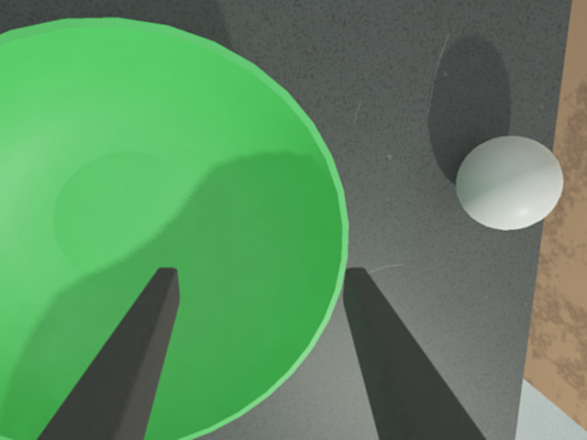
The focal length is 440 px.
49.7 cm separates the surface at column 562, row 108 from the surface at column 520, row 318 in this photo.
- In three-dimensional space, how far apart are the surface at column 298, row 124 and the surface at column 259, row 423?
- Between the surface at column 298, row 124 and the surface at column 259, row 423, the distance is 30.1 cm.
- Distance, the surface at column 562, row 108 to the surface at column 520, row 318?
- Straight-line distance, the surface at column 562, row 108 to the surface at column 520, row 318: 49.7 cm.
